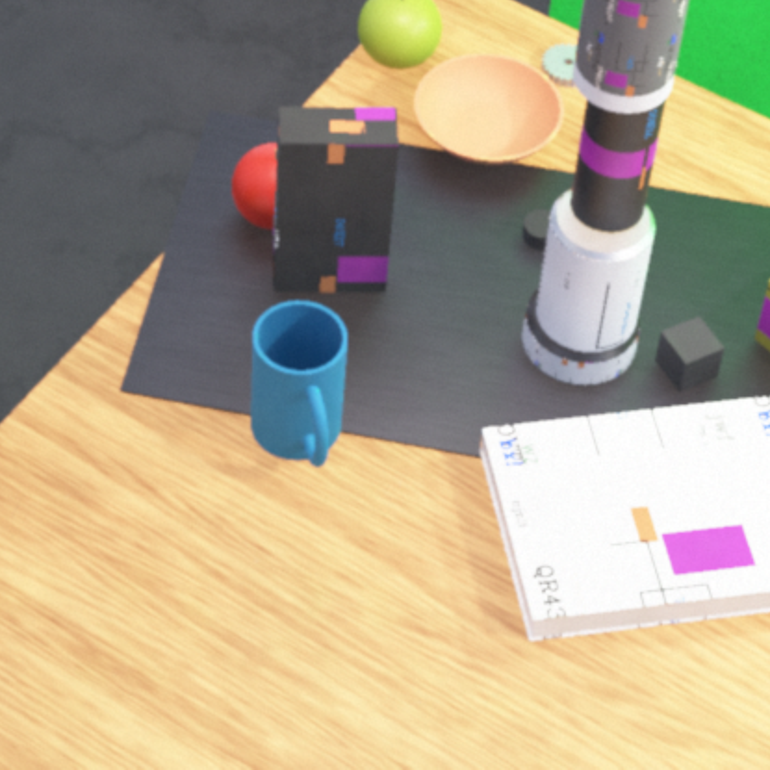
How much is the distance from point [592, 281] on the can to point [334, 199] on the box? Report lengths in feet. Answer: 0.7 ft
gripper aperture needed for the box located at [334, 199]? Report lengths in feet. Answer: 0.3 ft
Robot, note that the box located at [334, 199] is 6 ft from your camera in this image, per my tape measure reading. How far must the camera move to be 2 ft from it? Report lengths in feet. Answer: 4 ft
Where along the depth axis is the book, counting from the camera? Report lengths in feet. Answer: 5.7 ft
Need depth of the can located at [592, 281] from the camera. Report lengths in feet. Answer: 5.8 ft
